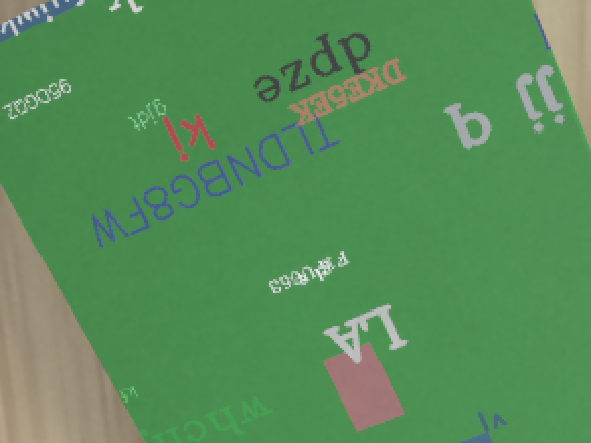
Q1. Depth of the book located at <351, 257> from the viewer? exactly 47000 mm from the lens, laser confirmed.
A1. I think there's been a mix-up: it looks like 247 mm, not 47000 mm.

